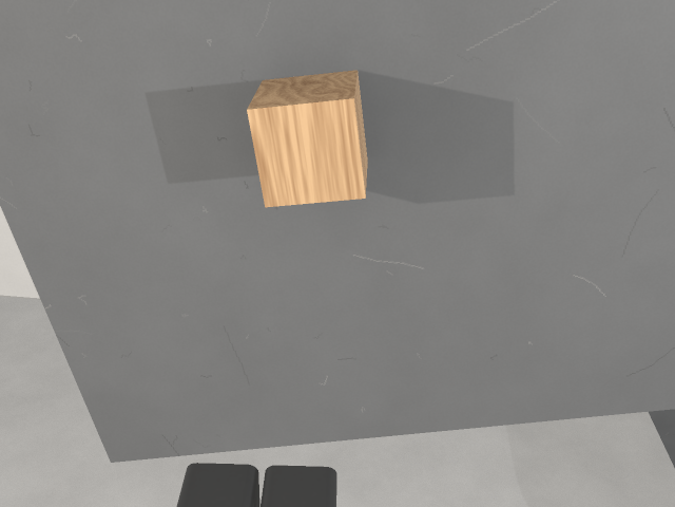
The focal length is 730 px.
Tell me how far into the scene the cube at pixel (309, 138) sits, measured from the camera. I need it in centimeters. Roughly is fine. 21cm
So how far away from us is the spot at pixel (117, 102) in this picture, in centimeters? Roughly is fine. 24cm
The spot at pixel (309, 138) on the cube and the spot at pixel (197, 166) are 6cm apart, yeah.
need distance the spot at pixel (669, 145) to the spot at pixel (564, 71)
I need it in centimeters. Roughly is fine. 5cm
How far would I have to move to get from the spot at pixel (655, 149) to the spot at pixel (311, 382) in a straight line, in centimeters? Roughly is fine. 16cm
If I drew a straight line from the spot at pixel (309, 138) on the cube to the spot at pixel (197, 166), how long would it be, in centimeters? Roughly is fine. 6cm
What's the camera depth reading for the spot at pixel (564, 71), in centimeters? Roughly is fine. 24cm
